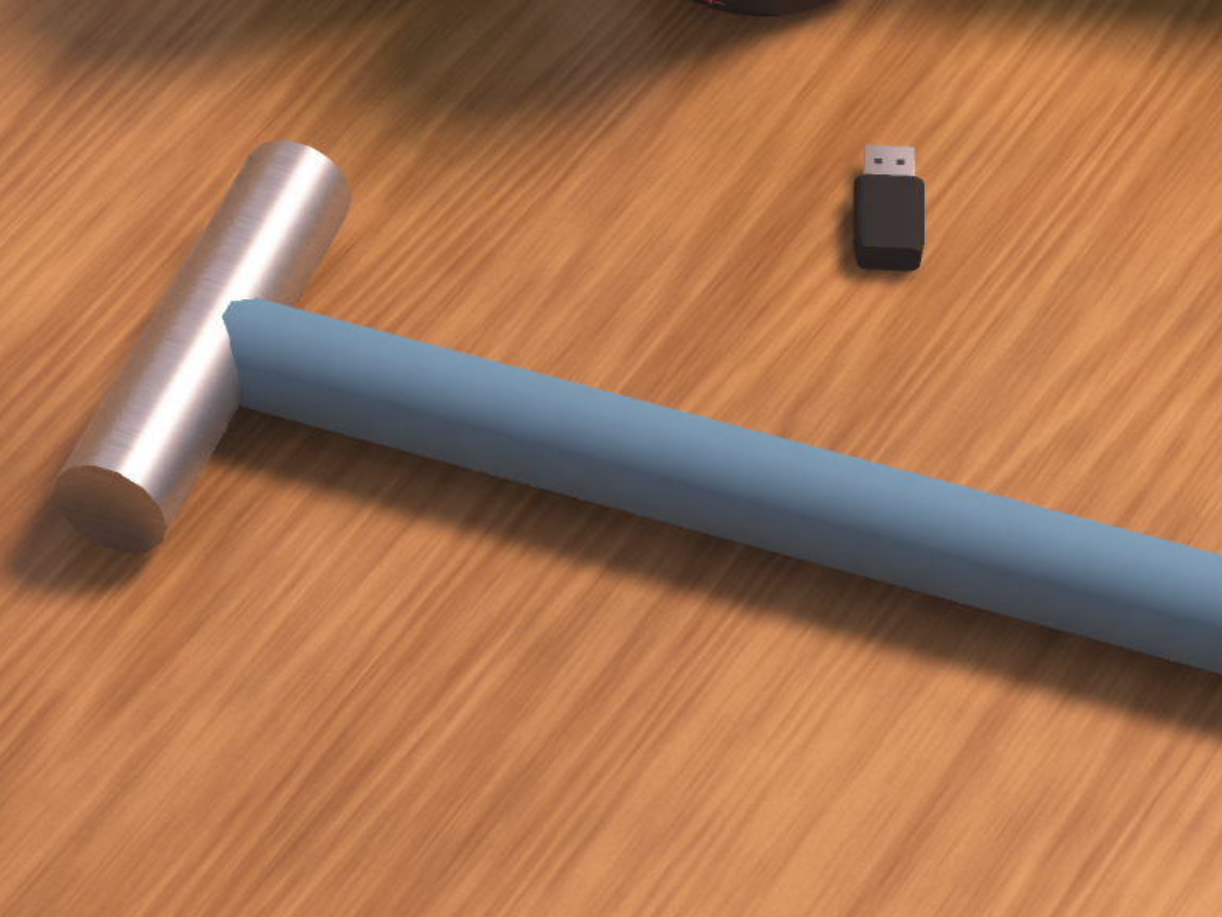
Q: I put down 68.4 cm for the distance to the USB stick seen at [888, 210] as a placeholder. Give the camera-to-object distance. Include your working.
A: Actual span ≈ 1.7 cm
Edges: (853, 208), (923, 208)
Span in the image = 923 - 853 = 70 px
Focal length ≈ 4320 px
Depth = focal length * actual span / span in the image = 4320 * 1.7 / 70 = 104.9 cm
